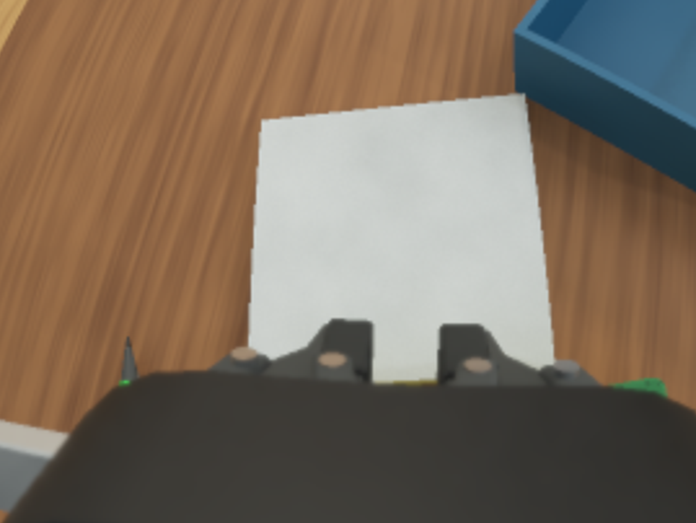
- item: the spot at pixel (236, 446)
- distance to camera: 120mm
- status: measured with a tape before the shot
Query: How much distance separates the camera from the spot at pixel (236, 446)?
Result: 120mm from the camera.
